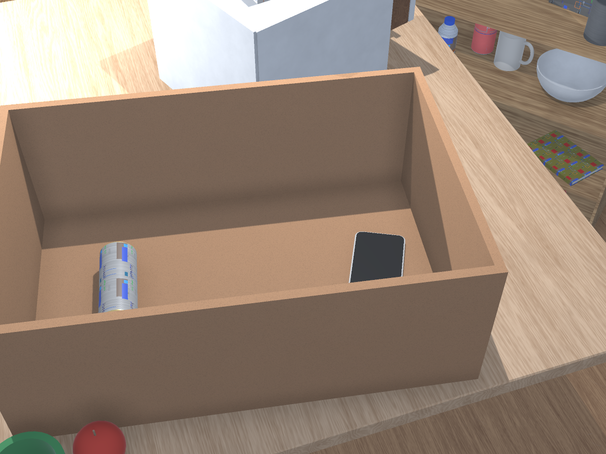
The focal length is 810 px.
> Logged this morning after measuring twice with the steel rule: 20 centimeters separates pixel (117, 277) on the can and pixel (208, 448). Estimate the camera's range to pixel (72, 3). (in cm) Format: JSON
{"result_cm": 125}
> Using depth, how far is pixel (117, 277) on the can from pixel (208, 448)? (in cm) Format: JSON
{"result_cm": 20}
